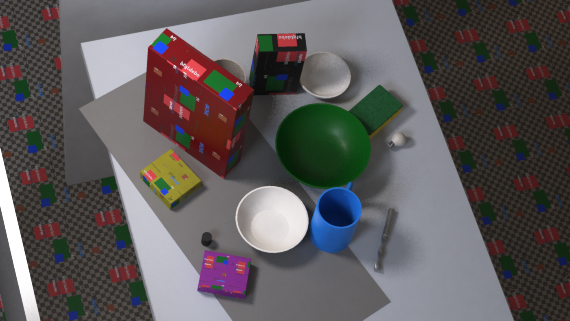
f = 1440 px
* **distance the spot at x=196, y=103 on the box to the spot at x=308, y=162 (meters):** 0.29
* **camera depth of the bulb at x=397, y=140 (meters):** 2.72
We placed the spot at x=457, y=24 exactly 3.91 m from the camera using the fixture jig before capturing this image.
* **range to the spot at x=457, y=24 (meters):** 3.91
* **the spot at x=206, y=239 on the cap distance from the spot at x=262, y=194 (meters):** 0.13
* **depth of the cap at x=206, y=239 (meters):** 2.55
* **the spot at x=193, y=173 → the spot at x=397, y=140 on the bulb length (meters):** 0.39
